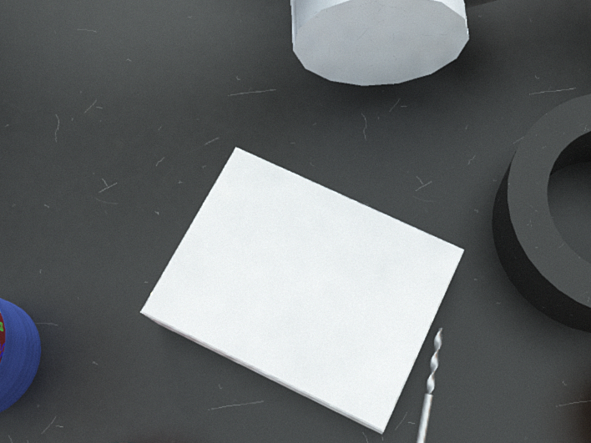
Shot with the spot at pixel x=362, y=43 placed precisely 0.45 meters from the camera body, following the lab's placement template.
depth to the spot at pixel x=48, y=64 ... 0.546 meters
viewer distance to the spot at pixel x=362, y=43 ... 0.45 meters
